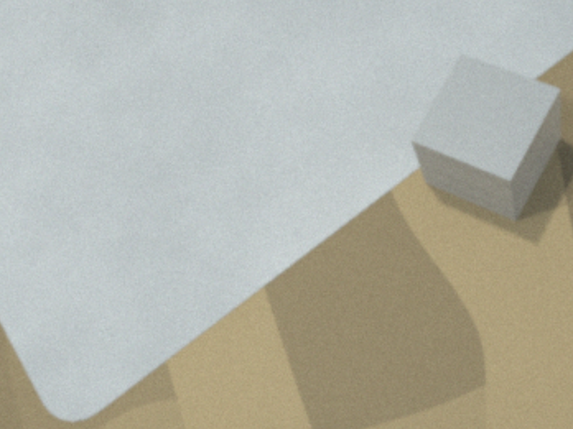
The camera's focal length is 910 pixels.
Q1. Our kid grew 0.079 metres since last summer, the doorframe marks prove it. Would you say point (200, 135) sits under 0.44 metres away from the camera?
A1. yes

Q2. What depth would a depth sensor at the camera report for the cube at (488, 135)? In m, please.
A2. 0.29 metres

